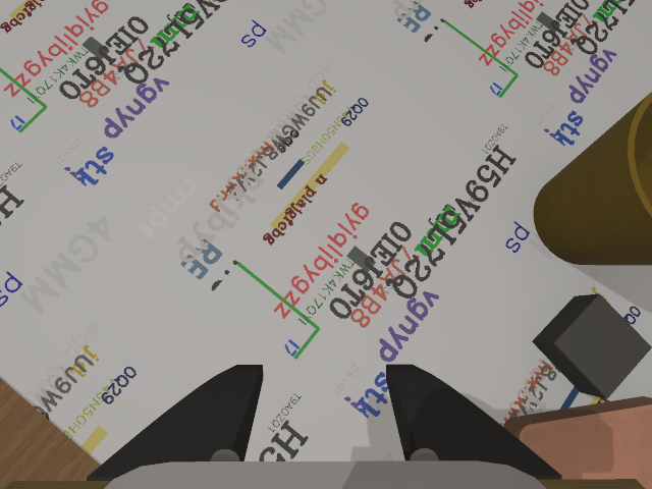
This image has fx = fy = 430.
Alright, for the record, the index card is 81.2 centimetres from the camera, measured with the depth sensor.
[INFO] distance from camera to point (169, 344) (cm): 25.2
